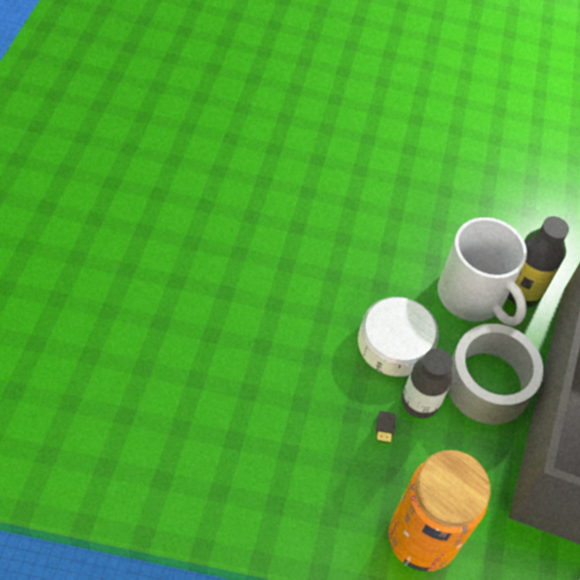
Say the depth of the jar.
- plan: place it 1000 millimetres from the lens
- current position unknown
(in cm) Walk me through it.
Actual size ≈ 6.8 cm
Endpoints: (404, 493), (474, 529)
Apparent size = √((474 − 404)² + (529 − 493)²) = 79 px
Focal length ≈ 930 px
Distance = focal length × actual size ÷ apparent size = 930 × 6.8 ÷ 79 = 80.1 cm
